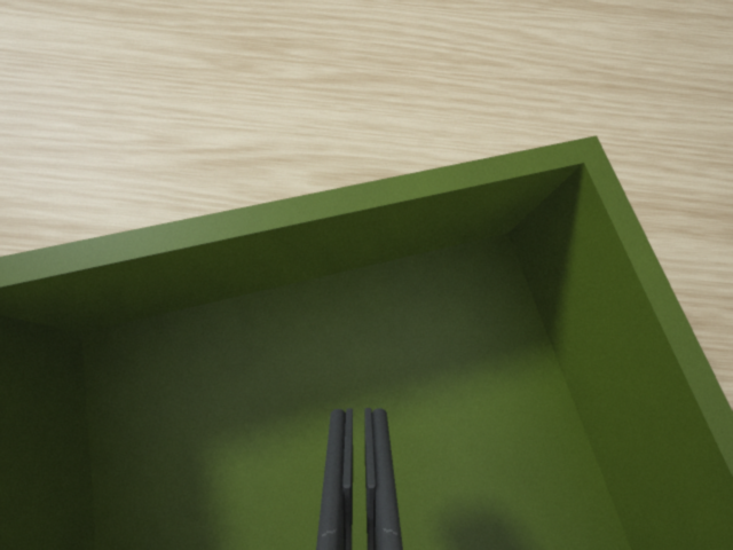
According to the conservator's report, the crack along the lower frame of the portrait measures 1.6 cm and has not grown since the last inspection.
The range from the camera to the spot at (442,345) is 13.9 cm.
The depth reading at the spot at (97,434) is 12.3 cm.
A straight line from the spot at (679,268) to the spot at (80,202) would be 24.1 cm long.
